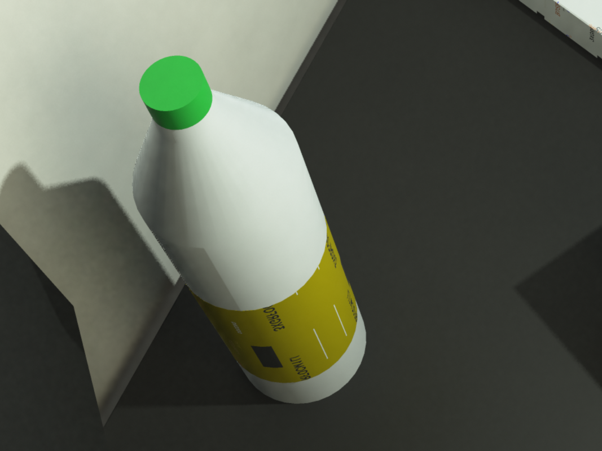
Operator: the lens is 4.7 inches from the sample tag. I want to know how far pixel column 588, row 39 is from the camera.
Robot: 33.3 inches.
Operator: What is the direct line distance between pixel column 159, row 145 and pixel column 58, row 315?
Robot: My estimate is 7 inches.
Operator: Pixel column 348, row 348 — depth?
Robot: Approximately 29.4 inches.
